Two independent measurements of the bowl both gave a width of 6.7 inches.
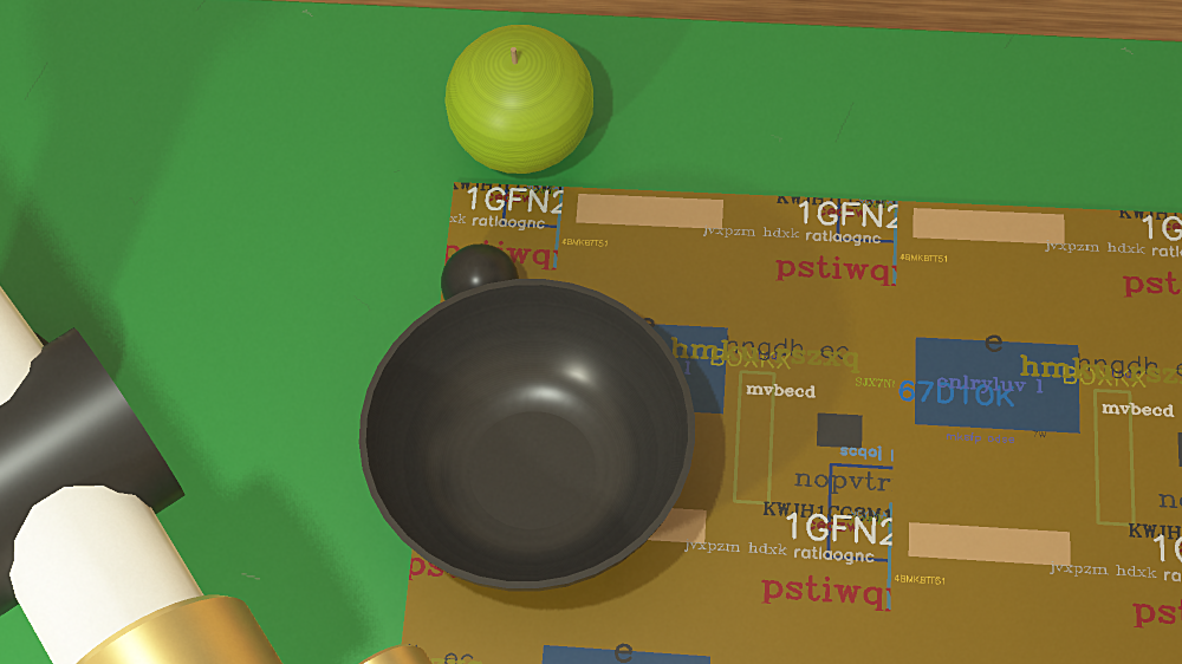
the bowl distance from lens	44.5 inches
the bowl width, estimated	6.7 inches
